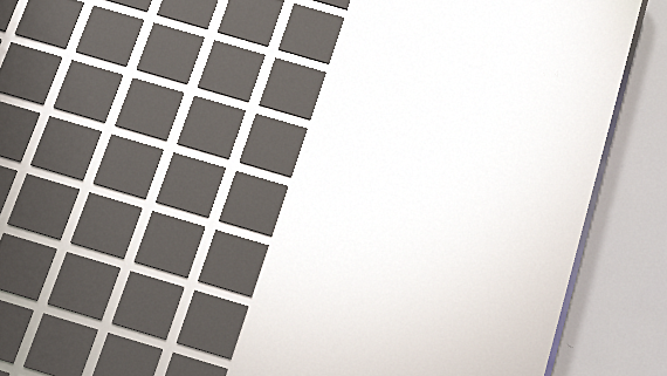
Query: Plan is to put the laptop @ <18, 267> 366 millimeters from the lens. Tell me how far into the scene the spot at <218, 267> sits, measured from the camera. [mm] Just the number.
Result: 435
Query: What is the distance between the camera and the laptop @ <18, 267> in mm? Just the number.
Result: 433
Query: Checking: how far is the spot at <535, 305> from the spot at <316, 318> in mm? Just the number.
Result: 62
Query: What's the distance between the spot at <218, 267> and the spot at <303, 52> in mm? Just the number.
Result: 72
